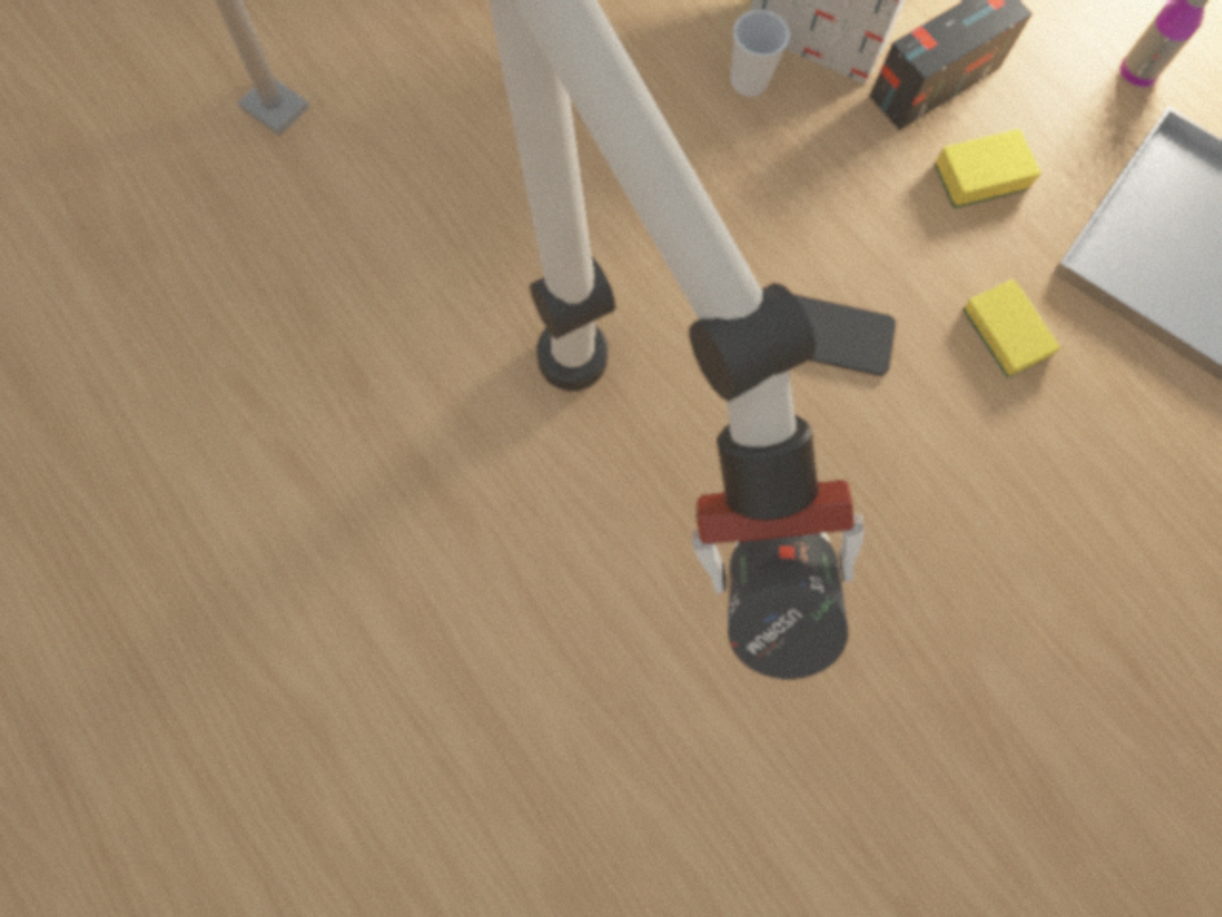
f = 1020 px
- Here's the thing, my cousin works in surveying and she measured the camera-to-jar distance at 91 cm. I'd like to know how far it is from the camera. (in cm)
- 91 cm
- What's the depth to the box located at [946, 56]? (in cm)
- 144.5 cm
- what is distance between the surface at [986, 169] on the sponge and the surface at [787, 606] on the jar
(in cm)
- 88.3 cm
